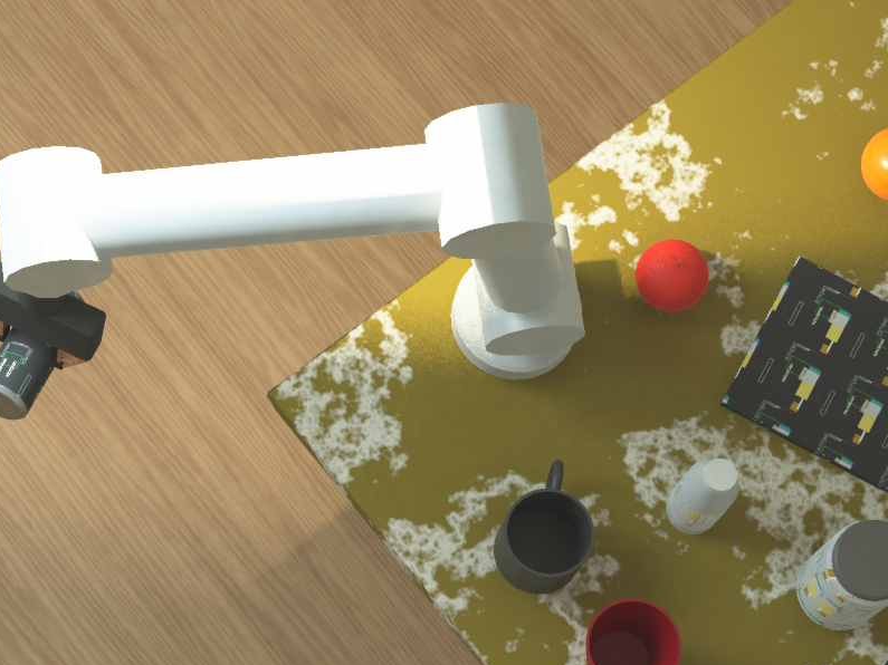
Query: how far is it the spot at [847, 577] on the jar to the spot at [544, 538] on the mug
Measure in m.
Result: approximately 0.29 metres
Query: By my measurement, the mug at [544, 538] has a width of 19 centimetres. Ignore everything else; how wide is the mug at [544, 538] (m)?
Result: 0.19 metres
